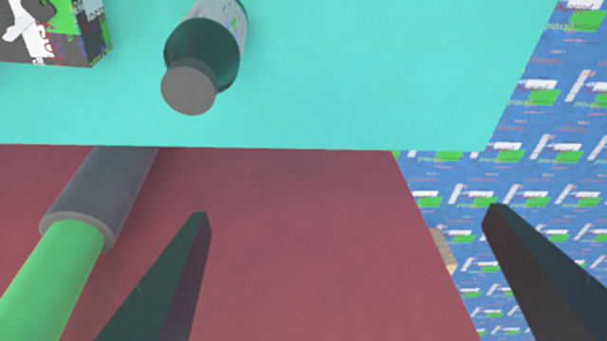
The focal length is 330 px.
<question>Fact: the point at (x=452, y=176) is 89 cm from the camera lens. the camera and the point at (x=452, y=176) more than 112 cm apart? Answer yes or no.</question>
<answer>No.</answer>
